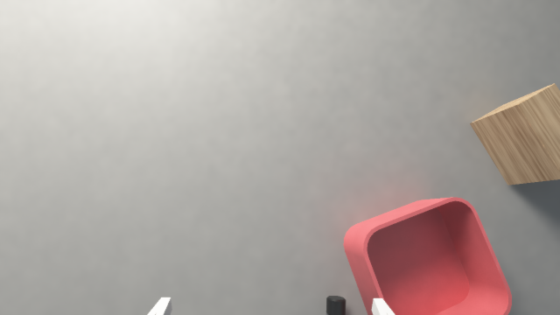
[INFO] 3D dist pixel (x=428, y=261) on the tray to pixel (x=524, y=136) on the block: 12 cm
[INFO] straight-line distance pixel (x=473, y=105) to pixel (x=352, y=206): 15 cm
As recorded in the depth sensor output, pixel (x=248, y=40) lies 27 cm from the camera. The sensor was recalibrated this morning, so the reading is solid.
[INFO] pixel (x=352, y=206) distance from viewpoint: 25 cm
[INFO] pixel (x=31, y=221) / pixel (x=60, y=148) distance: 6 cm
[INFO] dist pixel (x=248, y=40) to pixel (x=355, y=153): 14 cm
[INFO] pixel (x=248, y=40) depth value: 27 cm
